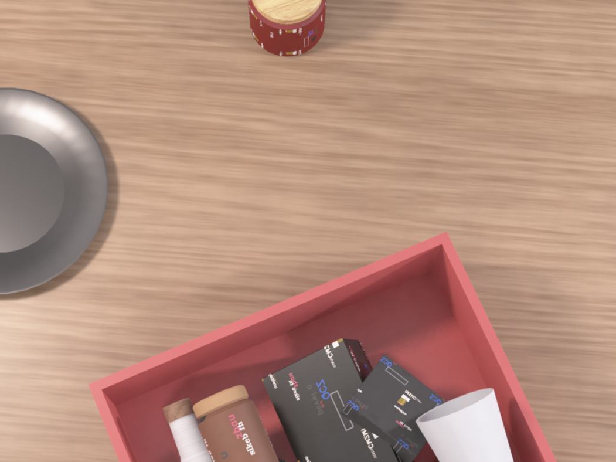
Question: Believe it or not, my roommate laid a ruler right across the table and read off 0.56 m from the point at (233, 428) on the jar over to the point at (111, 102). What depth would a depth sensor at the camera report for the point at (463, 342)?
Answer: about 2.03 m

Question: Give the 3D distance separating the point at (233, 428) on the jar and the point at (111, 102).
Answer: 0.56 m

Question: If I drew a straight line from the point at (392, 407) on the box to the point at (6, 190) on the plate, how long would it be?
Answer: about 0.65 m

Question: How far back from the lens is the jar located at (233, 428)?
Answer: about 1.84 m

